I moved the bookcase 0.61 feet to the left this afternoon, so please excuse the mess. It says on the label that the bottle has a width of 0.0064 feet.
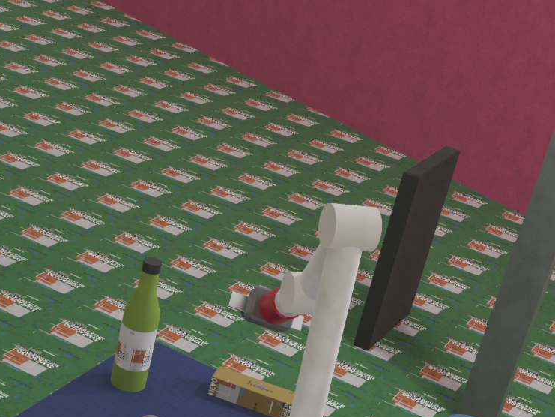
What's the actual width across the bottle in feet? Roughly 0.2 feet. The 0.0064 feet figure must have the wrong number or unit.
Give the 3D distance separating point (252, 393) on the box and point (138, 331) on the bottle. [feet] Around 0.7 feet.
